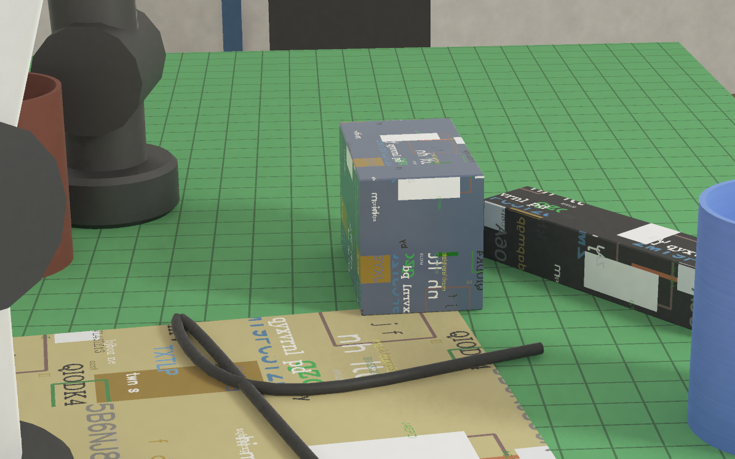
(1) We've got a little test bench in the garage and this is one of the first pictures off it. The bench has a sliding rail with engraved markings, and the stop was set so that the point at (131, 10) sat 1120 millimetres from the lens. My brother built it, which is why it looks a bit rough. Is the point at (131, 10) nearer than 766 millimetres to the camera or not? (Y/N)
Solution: N
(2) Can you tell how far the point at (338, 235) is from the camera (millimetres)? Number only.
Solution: 1114
